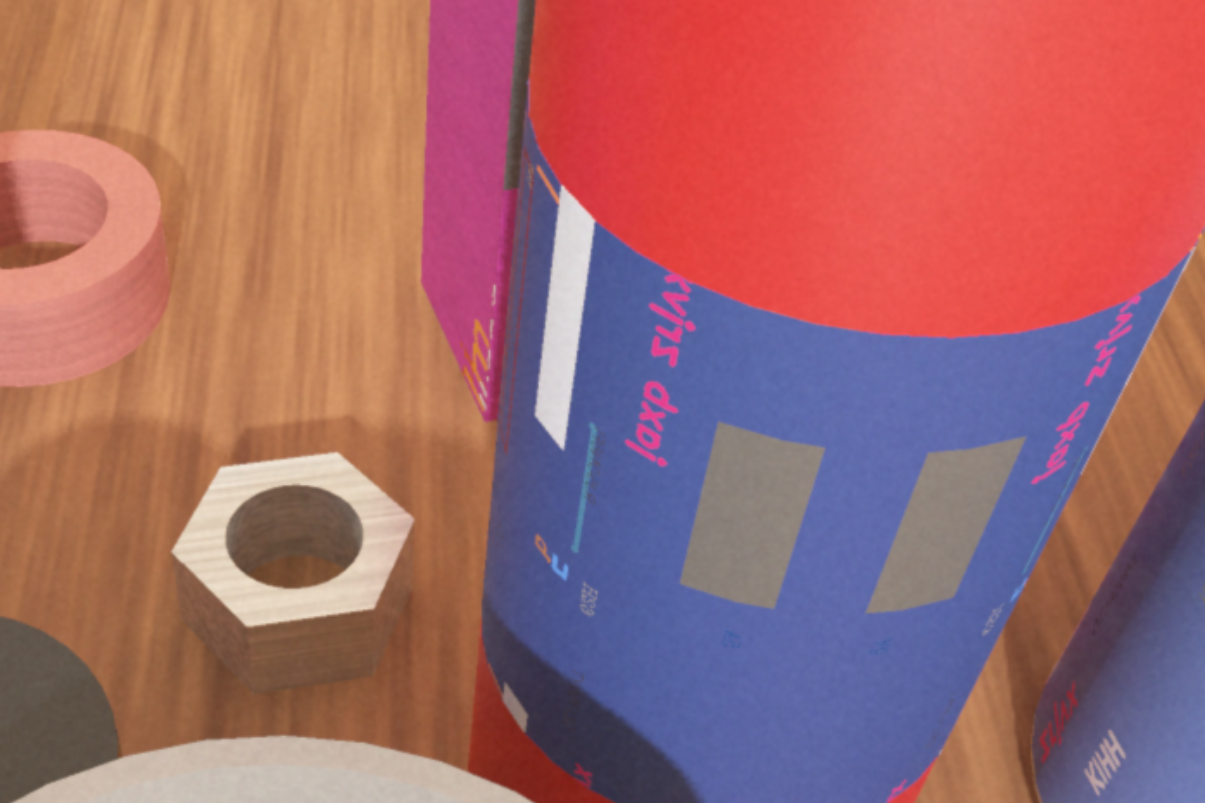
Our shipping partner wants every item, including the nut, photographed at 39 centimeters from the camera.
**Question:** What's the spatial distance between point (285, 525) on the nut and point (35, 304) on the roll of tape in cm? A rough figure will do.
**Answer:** 6 centimeters

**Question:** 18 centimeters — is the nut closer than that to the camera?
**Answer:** No

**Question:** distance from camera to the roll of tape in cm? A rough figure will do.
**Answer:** 27 centimeters

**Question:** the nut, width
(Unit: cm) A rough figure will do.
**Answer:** 4 centimeters

